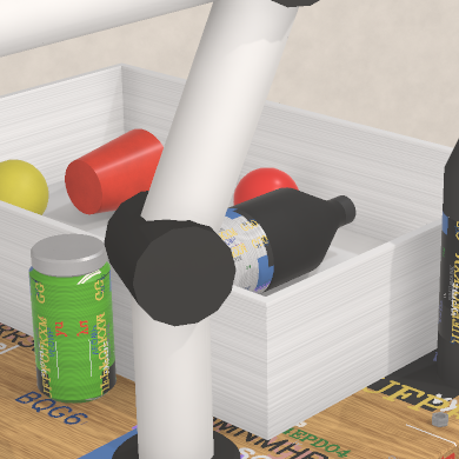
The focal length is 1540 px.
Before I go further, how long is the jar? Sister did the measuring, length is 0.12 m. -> 0.12 m.
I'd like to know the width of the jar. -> 0.05 m.
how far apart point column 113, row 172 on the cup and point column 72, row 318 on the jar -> 0.35 m.
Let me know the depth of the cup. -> 1.39 m.
